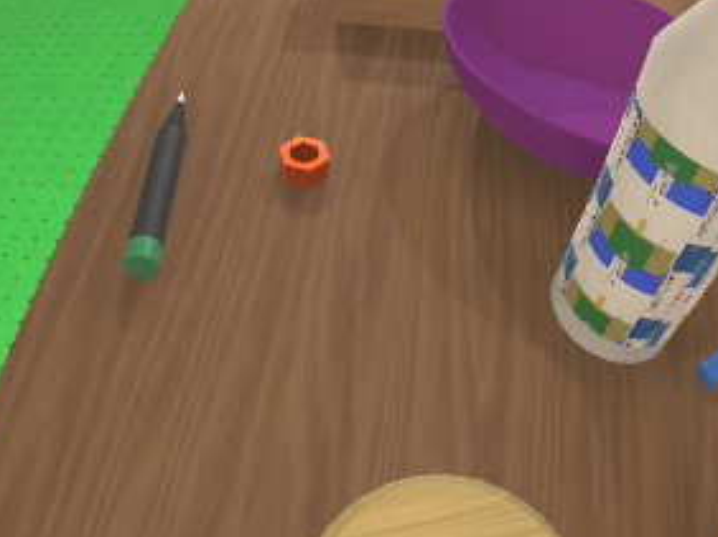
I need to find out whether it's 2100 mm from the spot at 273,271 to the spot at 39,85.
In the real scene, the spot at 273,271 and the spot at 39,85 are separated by 1677 mm, point to point.
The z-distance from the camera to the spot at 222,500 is 271 mm.
